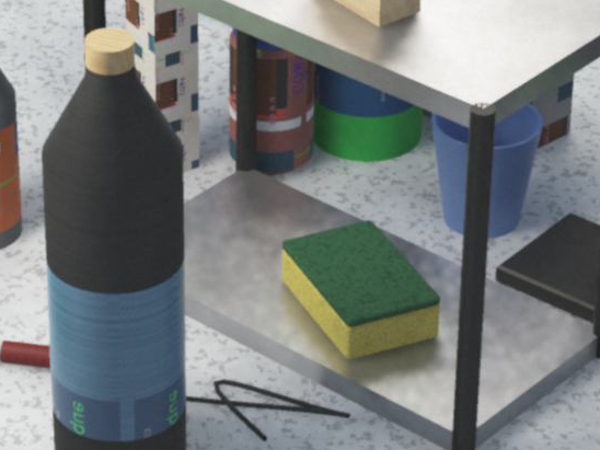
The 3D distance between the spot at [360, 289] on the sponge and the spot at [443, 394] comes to 0.1 m.
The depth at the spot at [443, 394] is 1.83 m.
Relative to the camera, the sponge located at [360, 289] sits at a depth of 1.87 m.
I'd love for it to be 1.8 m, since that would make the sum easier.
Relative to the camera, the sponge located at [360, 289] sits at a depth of 1.87 m.
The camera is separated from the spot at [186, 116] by 2.06 m.
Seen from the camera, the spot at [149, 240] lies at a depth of 1.66 m.
